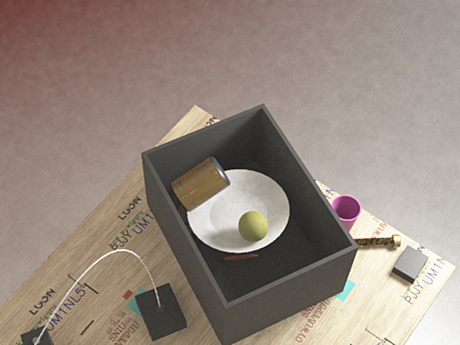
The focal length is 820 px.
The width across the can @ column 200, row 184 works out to 0.07m.
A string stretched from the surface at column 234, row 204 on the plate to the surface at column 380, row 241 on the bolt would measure 0.35m.
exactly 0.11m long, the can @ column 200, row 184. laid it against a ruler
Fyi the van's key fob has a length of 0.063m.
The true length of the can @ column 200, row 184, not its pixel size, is 0.11m.
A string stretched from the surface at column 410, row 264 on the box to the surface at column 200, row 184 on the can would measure 0.51m.
